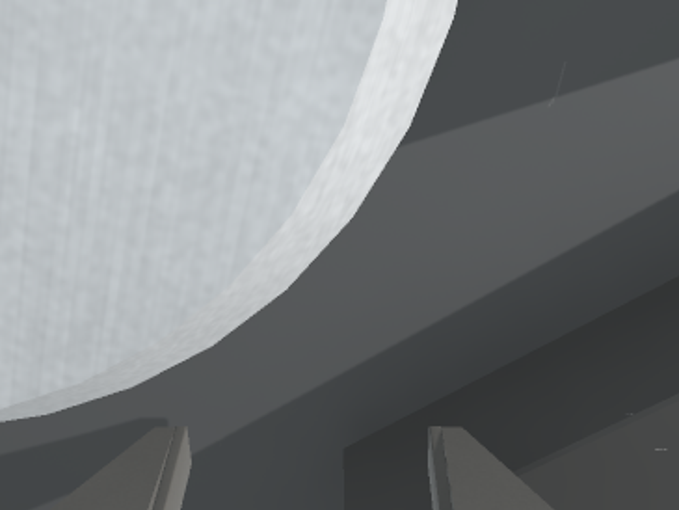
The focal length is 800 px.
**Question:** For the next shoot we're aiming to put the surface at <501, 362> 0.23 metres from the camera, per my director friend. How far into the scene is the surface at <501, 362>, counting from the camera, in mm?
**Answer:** 186 mm

